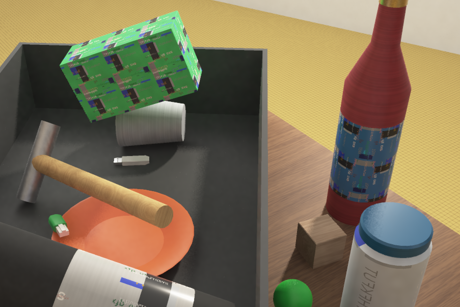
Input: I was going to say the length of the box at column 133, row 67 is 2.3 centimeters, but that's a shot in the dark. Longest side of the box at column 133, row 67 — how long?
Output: The span of the box at column 133, row 67 along its longest direction is 17.4 centimeters.
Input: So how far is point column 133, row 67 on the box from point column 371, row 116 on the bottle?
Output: The segment joining point column 133, row 67 on the box and point column 371, row 116 on the bottle has a length of 31.6 centimeters.
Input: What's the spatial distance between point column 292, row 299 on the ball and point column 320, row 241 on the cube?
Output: The distance from point column 292, row 299 on the ball to point column 320, row 241 on the cube is 9.4 centimeters.
